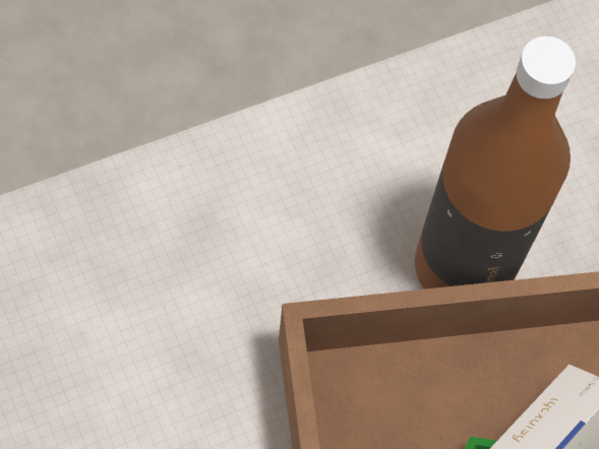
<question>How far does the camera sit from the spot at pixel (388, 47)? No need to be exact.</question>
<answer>approximately 193 centimetres</answer>
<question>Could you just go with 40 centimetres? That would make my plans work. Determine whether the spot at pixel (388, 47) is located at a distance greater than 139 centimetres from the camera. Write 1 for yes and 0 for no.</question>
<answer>1</answer>
